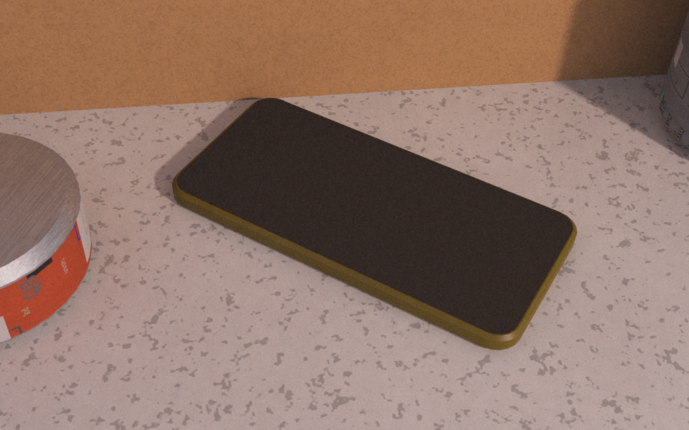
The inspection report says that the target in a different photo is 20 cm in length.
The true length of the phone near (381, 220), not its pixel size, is 15 cm.
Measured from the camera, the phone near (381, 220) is 36 cm away.
